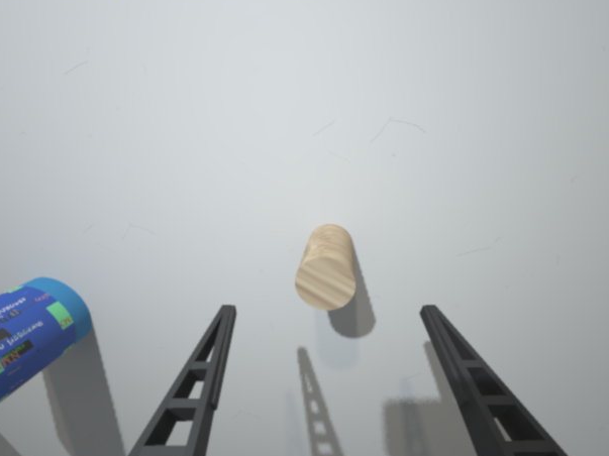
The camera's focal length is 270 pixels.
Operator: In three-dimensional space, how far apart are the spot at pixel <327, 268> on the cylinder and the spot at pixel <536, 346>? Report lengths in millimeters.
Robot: 169 millimetres
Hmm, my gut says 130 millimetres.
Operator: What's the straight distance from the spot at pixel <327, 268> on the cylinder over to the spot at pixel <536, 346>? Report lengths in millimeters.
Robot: 169 millimetres
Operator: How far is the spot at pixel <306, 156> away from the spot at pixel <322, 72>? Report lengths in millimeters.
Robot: 47 millimetres
